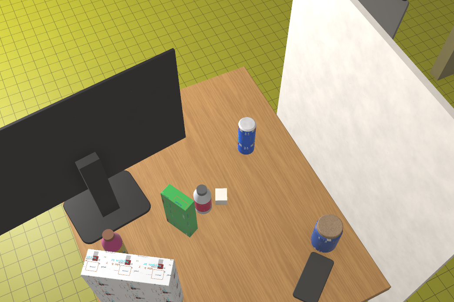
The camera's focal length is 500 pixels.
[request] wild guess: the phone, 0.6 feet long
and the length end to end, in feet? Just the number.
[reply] 0.5
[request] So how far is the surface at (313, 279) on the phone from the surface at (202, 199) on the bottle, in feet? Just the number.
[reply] 1.2
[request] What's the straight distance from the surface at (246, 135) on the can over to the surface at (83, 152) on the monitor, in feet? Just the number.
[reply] 1.6
